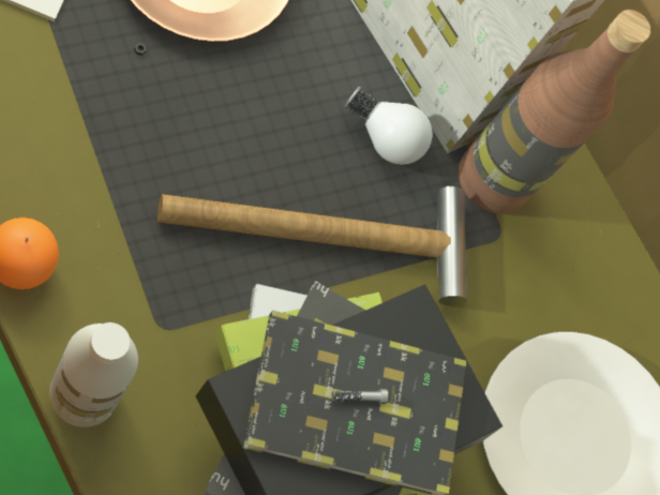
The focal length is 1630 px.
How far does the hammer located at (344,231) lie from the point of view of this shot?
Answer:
1.49 metres
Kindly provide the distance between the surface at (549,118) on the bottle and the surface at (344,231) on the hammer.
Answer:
0.22 metres
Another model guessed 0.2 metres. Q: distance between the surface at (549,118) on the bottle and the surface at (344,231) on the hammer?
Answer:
0.22 metres
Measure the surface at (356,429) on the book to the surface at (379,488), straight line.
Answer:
0.05 metres
